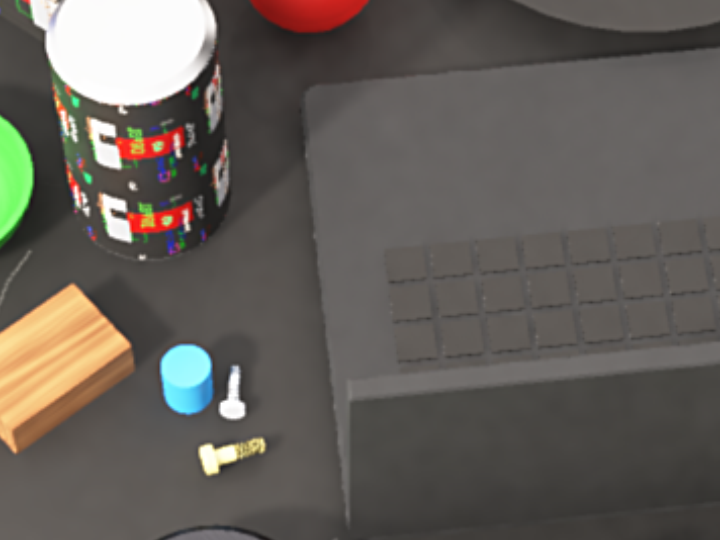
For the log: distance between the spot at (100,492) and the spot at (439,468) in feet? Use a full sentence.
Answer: From the spot at (100,492) to the spot at (439,468) it is 0.6 feet.
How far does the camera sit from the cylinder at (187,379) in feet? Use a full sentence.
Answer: The camera sees the cylinder at (187,379) at a depth of 4.5 feet.
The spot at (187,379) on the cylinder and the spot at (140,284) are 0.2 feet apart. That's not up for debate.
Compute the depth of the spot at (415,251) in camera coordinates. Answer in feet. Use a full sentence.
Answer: Relative to the camera, the spot at (415,251) sits at a depth of 4.3 feet.
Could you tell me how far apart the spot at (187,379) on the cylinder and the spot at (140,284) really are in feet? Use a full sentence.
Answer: As the crow flies, the spot at (187,379) on the cylinder to the spot at (140,284) is 0.2 feet.
